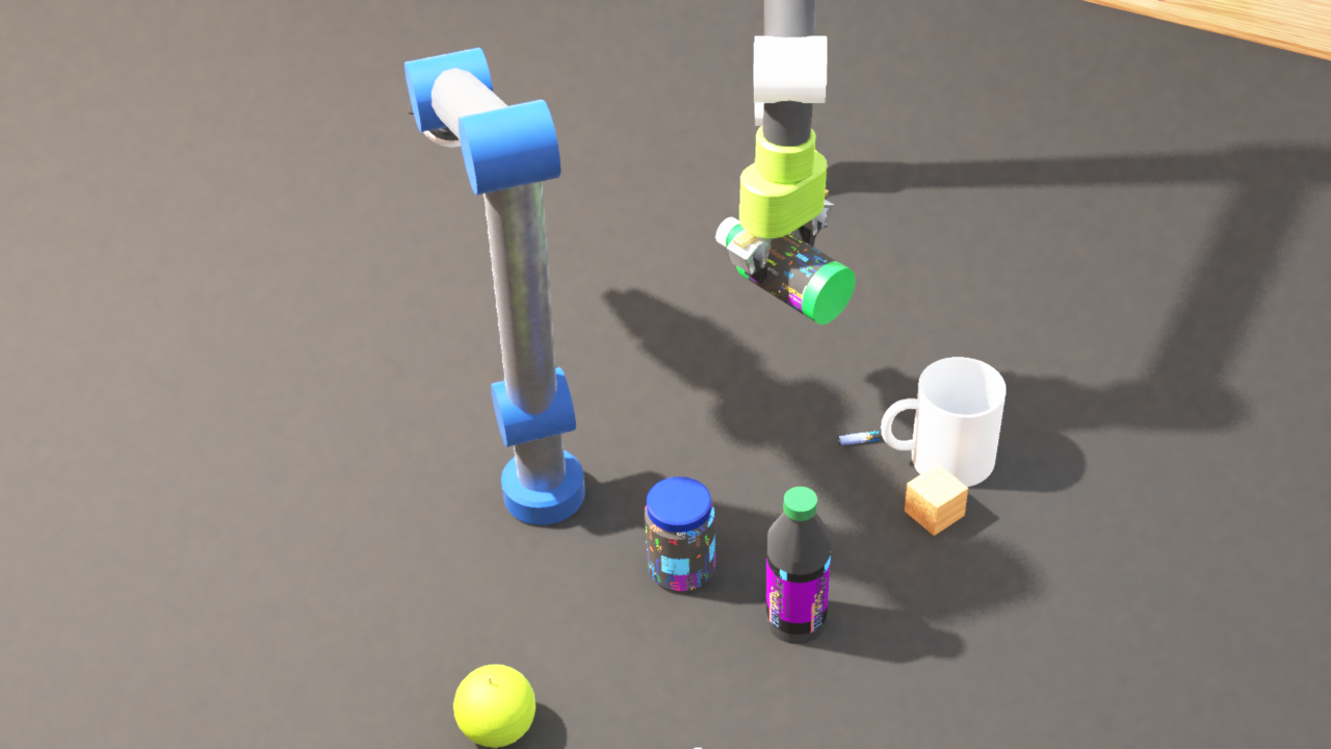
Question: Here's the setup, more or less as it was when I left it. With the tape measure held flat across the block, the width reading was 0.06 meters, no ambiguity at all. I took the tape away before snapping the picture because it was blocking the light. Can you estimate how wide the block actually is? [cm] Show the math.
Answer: Actual size ~ 6.0 cm (your figure)
No estimate is needed, so the answer is 6.0 cm.
